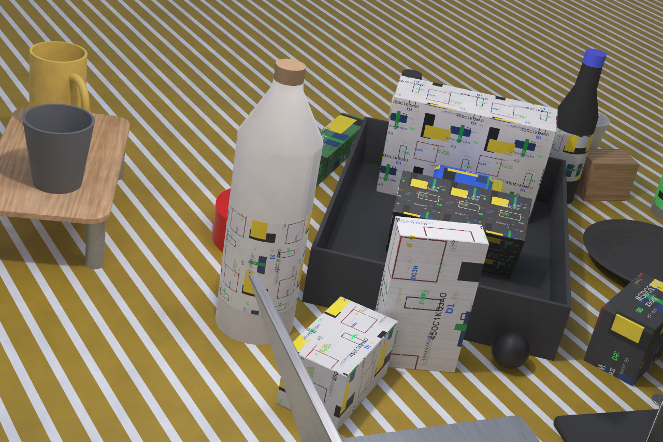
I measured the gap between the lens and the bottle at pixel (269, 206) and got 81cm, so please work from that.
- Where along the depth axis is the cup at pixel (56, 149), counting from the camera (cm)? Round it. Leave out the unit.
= 89
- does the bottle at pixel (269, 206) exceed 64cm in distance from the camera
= yep
